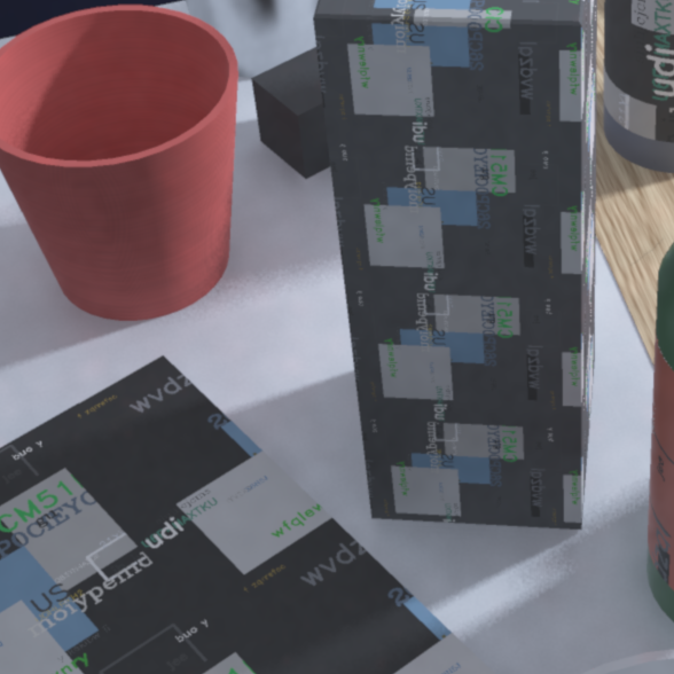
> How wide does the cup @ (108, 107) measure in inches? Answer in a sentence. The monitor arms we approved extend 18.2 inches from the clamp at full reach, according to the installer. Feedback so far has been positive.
The span of the cup @ (108, 107) from edge to edge is 3.2 inches.
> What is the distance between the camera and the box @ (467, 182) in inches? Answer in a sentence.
The box @ (467, 182) has a depth from the camera of 19.5 inches.
